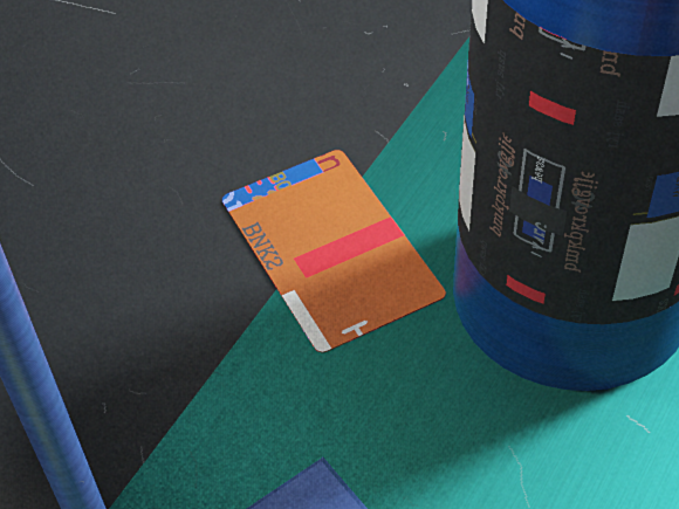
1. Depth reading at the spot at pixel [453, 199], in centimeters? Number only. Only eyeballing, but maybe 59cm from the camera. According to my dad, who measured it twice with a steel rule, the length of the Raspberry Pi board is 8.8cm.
48.4
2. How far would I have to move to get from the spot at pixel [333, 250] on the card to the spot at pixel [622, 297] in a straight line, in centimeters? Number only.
12.5
